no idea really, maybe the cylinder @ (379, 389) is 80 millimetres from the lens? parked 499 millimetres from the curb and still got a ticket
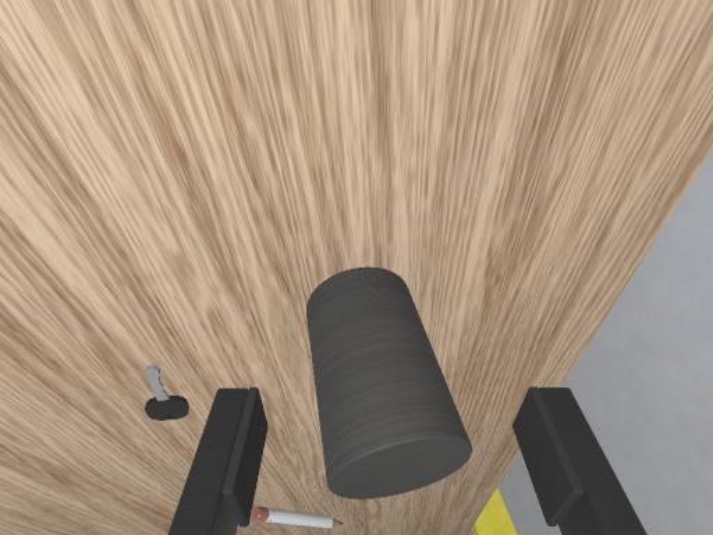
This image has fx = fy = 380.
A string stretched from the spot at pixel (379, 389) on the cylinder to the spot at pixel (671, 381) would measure 706 millimetres.
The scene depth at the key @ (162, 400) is 215 millimetres.
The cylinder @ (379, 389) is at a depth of 131 millimetres.
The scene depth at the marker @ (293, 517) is 396 millimetres.
